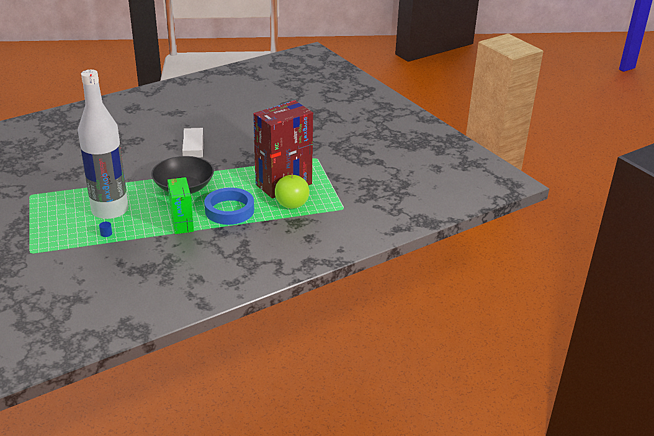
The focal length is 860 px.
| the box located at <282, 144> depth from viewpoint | 1.73 m |
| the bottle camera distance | 1.65 m |
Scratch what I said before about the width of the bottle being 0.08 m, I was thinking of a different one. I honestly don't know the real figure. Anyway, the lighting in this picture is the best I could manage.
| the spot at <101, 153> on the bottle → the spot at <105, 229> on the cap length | 0.15 m |
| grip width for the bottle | 0.07 m |
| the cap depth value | 1.68 m |
